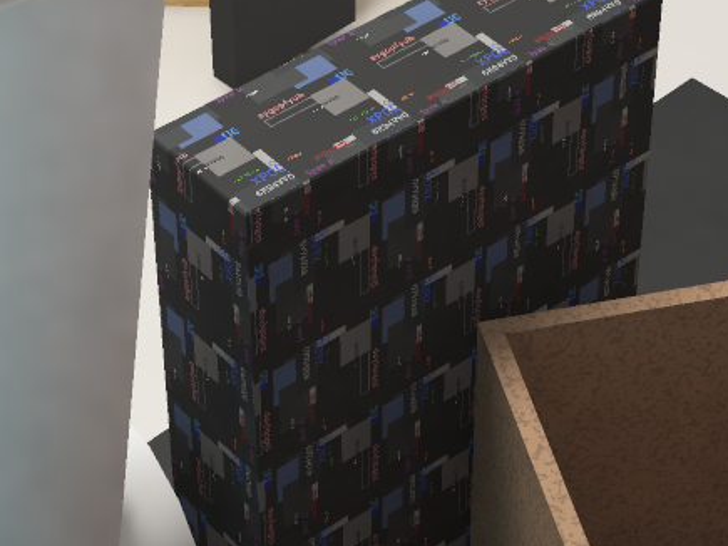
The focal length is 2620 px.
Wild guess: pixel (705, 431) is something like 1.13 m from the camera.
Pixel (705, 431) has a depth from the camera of 1.027 m.
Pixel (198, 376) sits 0.965 m from the camera.
